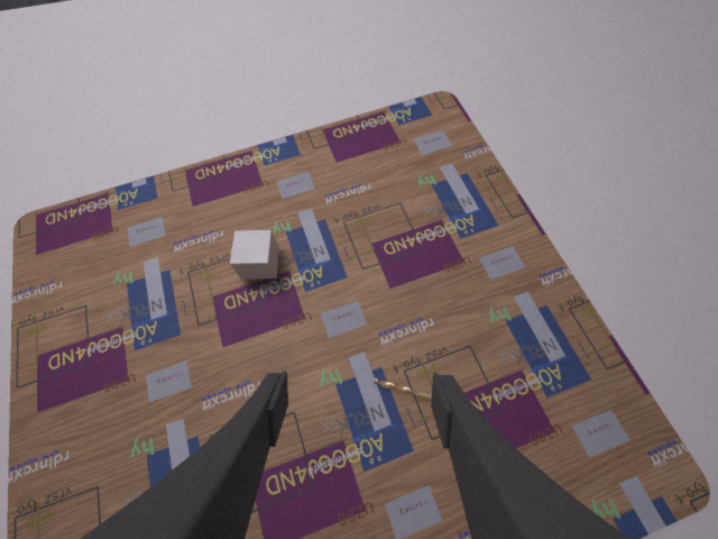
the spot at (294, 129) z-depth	0.44 metres
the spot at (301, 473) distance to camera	0.29 metres
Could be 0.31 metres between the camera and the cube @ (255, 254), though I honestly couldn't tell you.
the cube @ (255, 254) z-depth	0.34 metres
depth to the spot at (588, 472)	0.29 metres
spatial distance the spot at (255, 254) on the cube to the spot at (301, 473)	0.17 metres
